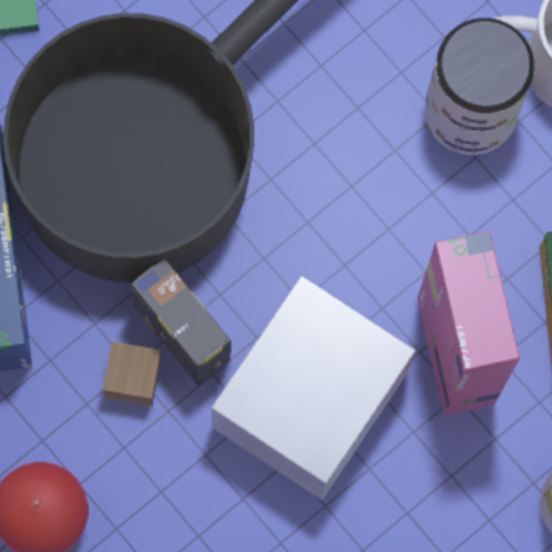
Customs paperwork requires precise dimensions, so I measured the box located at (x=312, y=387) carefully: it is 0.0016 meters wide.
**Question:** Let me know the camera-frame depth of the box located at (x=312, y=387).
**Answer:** 2.04 meters

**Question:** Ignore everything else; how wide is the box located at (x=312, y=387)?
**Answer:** About 0.09 meters, going by the photo. Is 0.0016 meters a typo?

